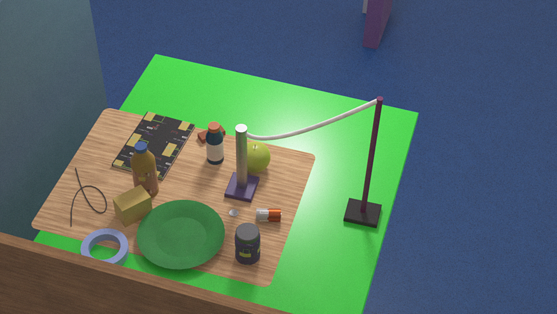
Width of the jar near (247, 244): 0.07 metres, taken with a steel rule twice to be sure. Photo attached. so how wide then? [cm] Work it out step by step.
True size ≈ 7.0 cm (your figure)
No estimate is needed, so the answer is 7.0 cm.
